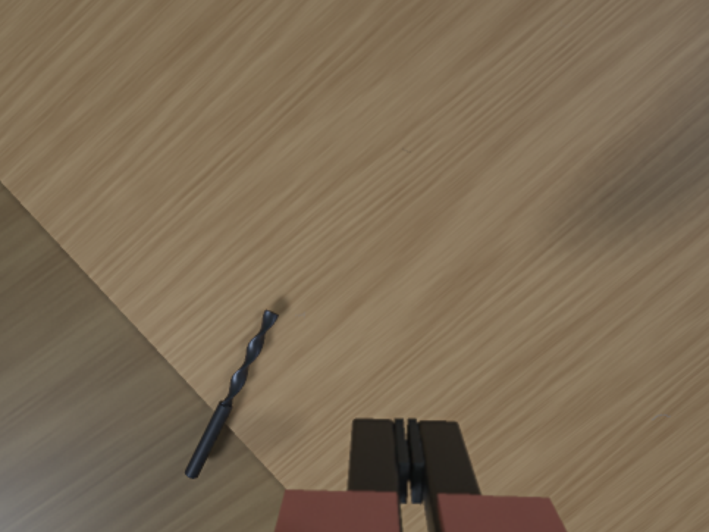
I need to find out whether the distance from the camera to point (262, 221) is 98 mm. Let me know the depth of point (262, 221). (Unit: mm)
about 184 mm
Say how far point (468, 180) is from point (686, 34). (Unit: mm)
about 75 mm
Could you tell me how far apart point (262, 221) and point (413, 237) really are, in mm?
about 46 mm
